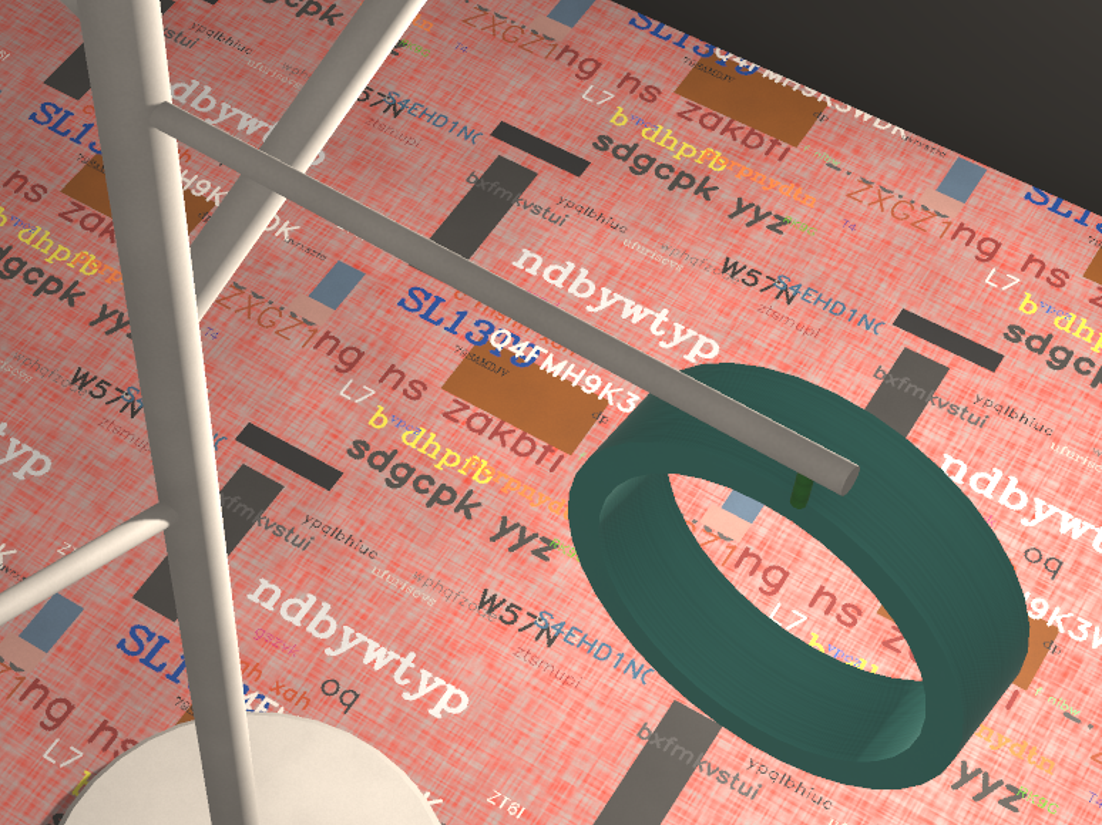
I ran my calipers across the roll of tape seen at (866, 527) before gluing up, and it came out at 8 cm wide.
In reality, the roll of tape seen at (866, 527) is 8 cm wide.
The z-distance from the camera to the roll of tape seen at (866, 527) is 35.8 cm.
